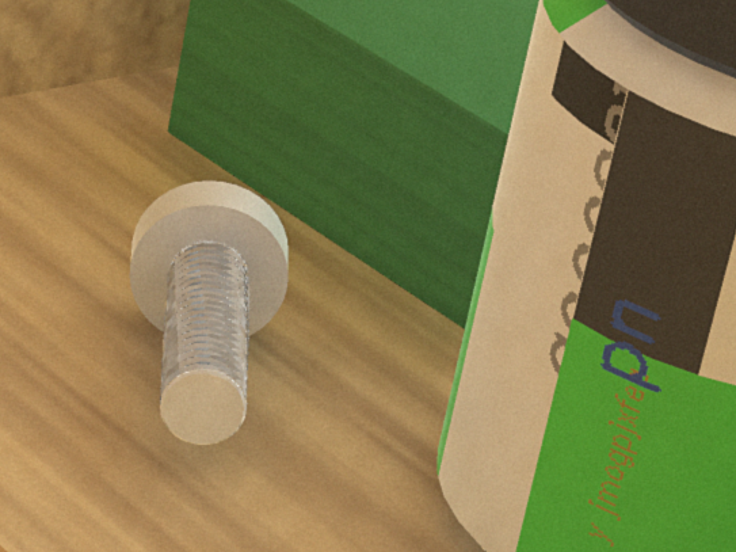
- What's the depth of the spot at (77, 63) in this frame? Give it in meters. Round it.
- 0.56 m
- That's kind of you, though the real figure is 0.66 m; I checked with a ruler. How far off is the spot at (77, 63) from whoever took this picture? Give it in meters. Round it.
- 0.66 m
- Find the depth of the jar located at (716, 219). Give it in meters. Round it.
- 0.48 m
